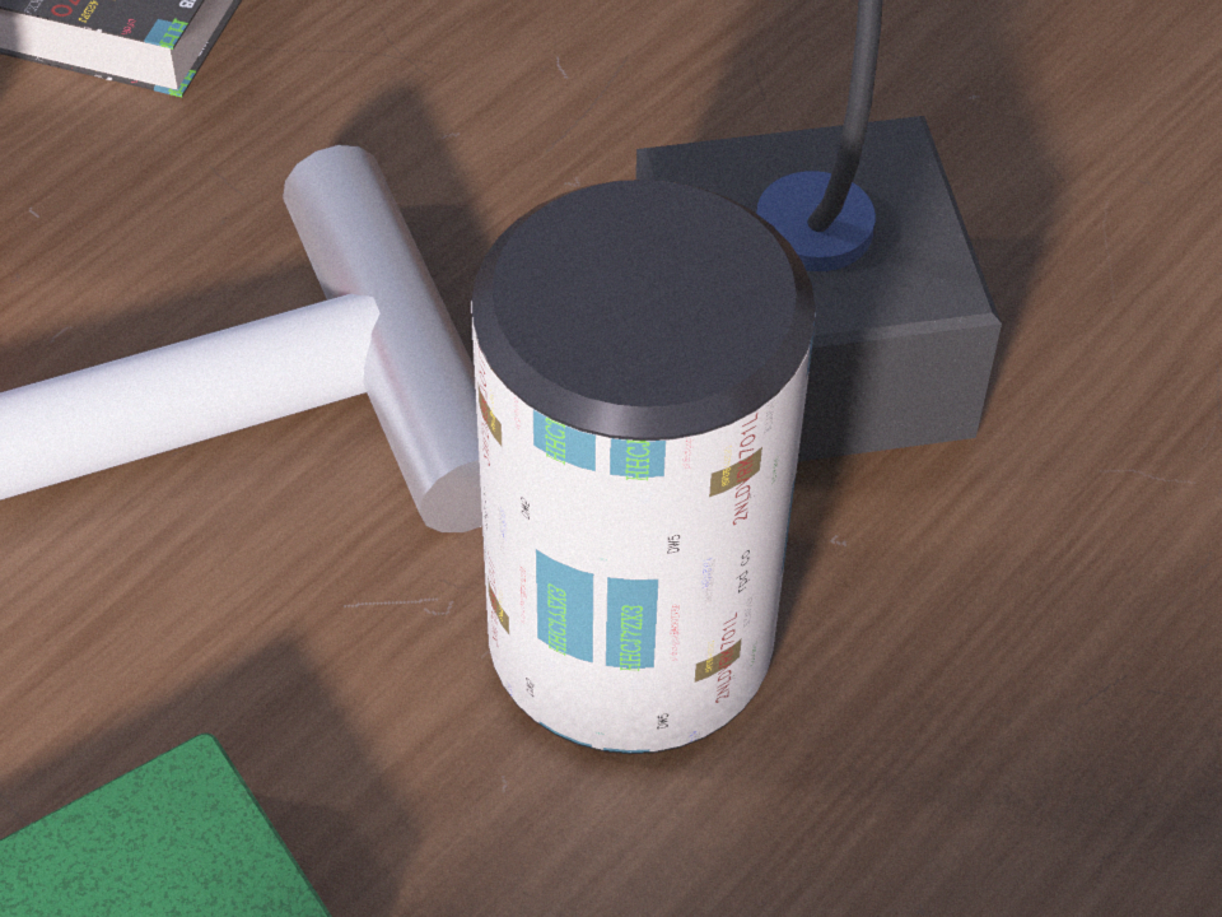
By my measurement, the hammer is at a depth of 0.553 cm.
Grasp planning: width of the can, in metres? 0.064m.
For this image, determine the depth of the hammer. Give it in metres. It looks closer to 0.553m, so I'd double-check that 0.553 cm.
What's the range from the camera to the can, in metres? 0.423m.
